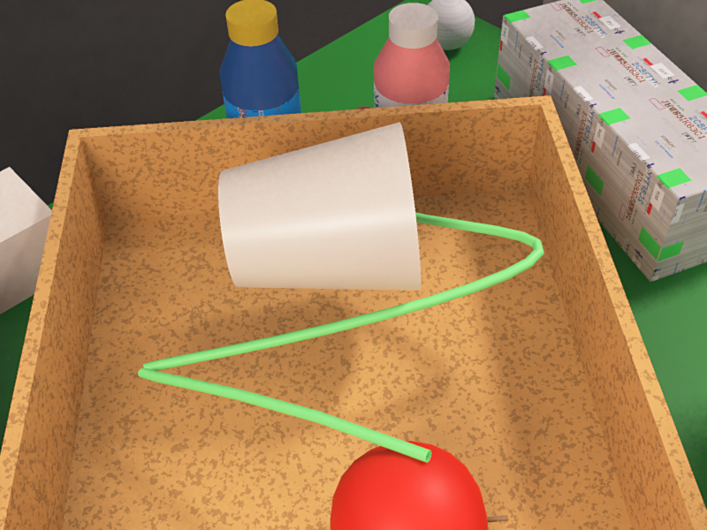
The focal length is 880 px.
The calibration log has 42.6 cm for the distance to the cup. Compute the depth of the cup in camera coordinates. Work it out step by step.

Depth ≈ 42.6 cm (given)
There's nothing to calculate: the depth is 42.6 cm.
